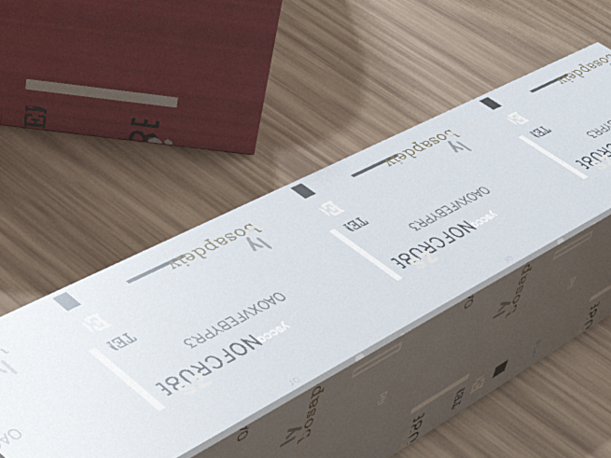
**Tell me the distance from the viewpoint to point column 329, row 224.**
31.2 centimeters.

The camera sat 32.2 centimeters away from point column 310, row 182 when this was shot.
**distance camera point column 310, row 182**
32.2 centimeters.

